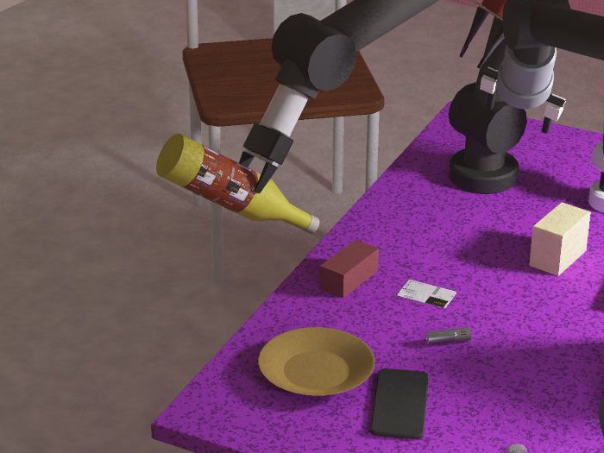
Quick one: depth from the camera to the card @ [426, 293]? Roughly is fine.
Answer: 2.6 m.
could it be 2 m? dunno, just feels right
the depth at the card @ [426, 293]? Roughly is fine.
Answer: 2.6 m.
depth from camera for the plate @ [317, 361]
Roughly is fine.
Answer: 2.4 m.
